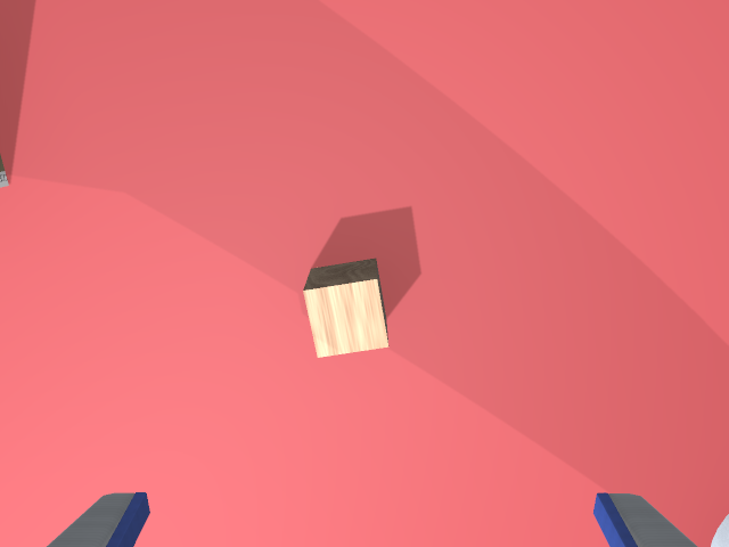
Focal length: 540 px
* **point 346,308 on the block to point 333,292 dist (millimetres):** 9
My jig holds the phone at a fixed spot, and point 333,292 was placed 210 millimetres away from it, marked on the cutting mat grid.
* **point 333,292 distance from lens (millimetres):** 210
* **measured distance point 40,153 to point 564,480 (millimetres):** 285
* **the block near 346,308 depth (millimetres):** 212
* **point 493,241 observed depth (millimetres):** 233
